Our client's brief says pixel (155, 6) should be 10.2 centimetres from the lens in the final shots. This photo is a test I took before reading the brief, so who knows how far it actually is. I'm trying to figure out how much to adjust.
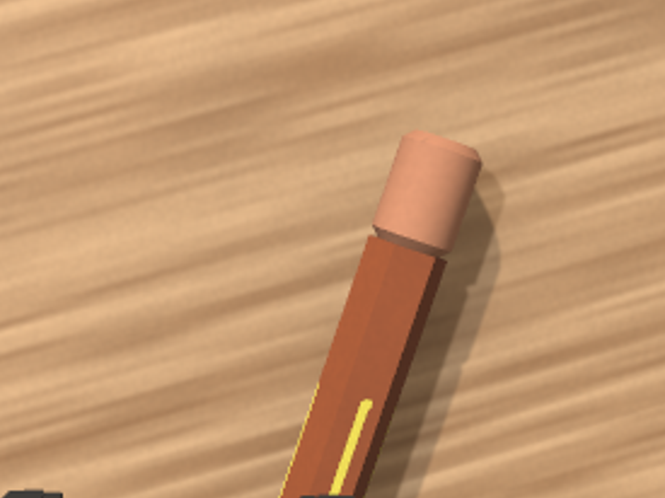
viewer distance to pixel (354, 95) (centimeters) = 14.4
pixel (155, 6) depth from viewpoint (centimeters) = 14
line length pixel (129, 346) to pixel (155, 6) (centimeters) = 3.4
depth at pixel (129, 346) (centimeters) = 14.3
